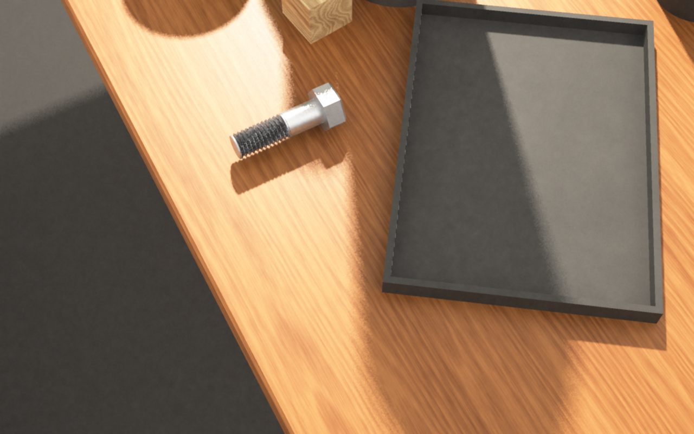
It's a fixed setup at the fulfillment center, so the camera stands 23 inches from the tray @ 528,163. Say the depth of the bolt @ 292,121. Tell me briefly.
The camera is 23 inches from the bolt @ 292,121.
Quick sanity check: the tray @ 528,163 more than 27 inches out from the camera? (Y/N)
N.
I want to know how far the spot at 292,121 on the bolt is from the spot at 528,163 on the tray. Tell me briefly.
It comes to 6 inches.
